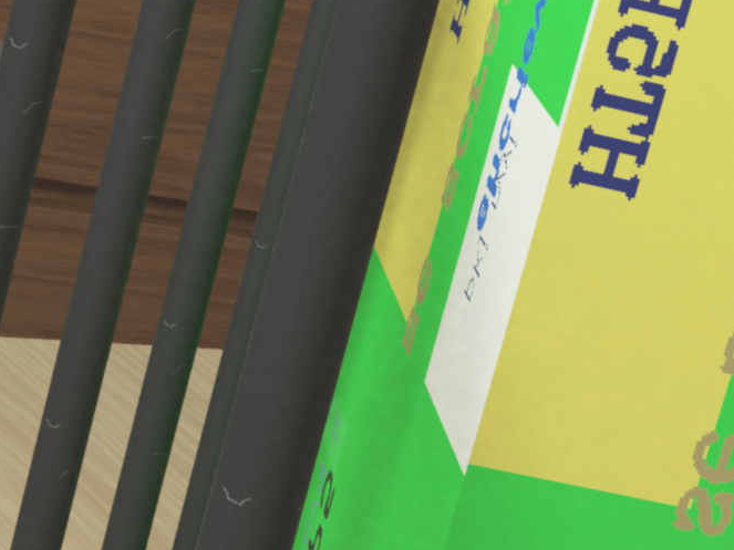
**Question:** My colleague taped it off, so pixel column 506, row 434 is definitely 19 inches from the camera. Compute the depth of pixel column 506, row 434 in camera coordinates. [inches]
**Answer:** 19 inches

